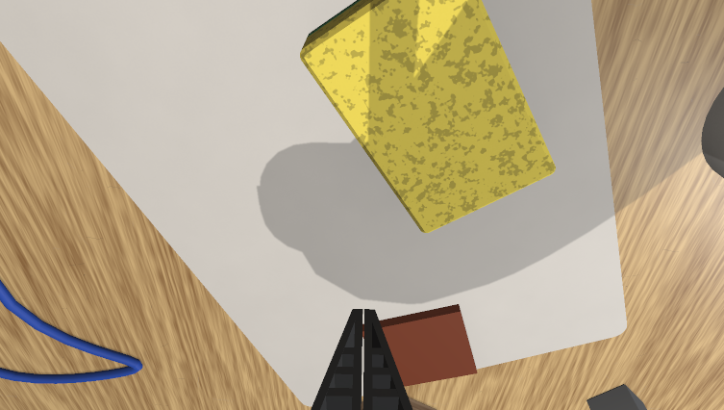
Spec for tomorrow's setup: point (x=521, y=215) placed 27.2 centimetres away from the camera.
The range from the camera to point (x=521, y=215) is 24.8 centimetres.
